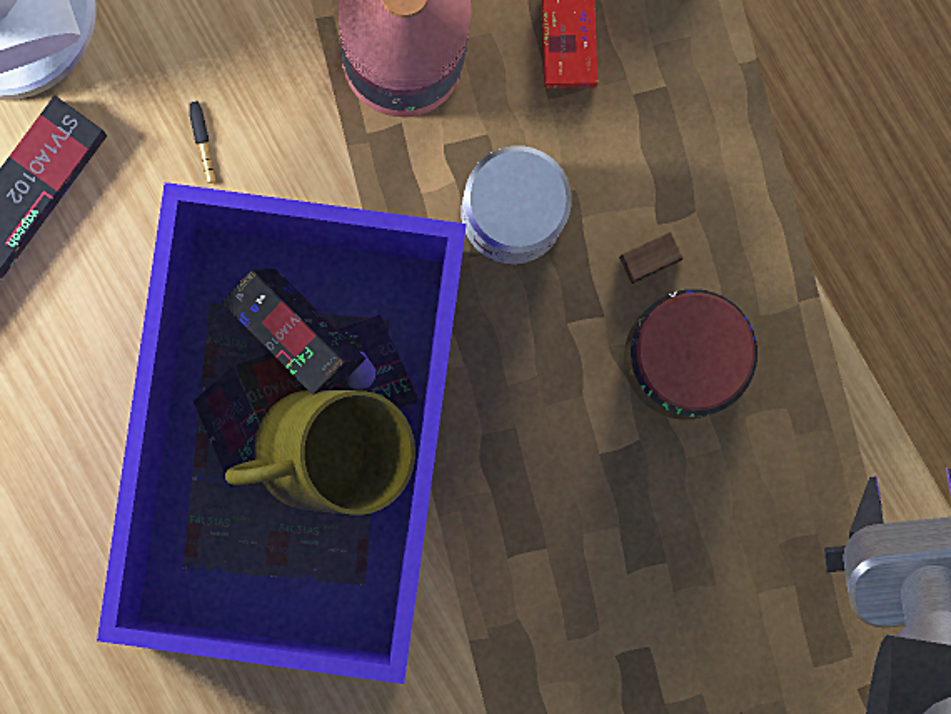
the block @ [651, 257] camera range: 2.5 m.
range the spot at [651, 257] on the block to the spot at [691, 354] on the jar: 0.1 m.
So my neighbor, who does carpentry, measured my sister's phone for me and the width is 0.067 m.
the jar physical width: 0.1 m.
